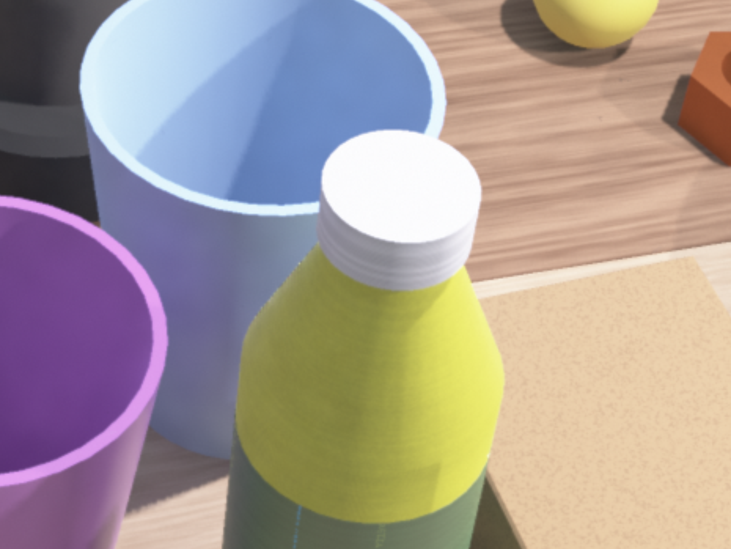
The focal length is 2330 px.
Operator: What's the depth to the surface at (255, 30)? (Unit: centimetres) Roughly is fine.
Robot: approximately 59 cm
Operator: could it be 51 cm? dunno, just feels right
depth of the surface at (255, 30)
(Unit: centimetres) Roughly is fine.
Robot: approximately 59 cm
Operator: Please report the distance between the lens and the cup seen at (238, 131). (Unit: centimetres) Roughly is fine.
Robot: approximately 61 cm
